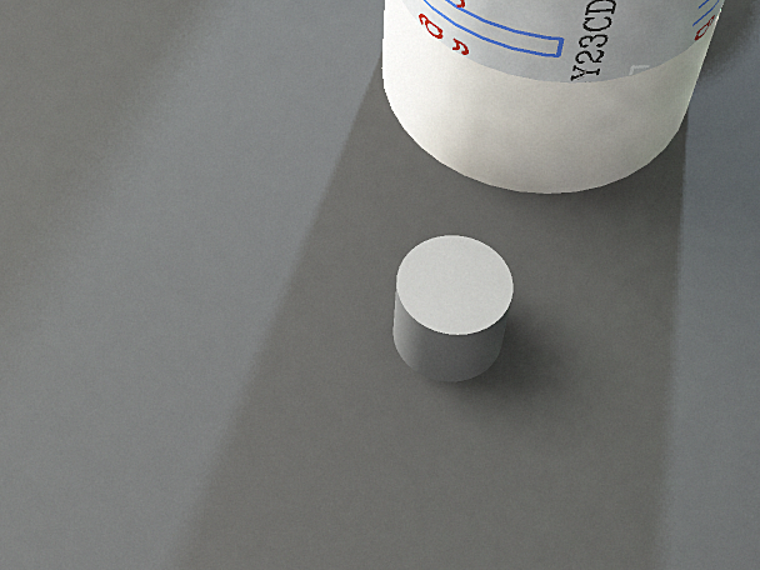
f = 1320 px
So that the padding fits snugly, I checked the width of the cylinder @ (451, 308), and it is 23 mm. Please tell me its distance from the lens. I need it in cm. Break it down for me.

Physical size = 2.3 cm (from the question)
Endpoints: (395, 301), (506, 315)
Apparent size = √((506 - 395)² + (315 - 301)²) = 112 px
Depth = focal length · physical size / apparent size = 1320 · 2.3 / 112 = 27.1 cm
